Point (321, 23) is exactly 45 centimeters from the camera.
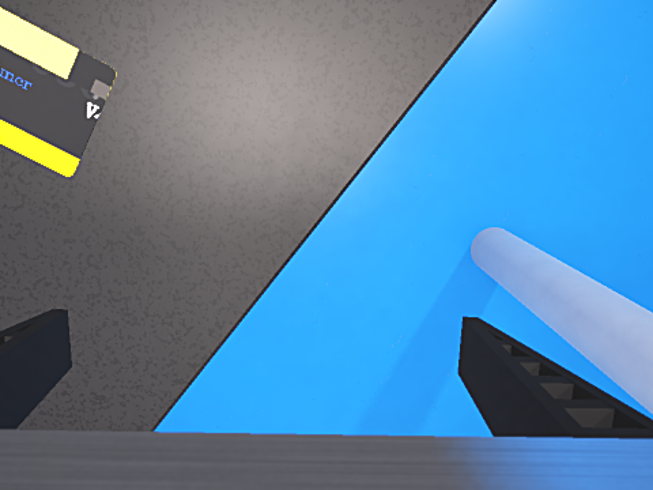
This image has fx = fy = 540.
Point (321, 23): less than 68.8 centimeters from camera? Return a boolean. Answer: true
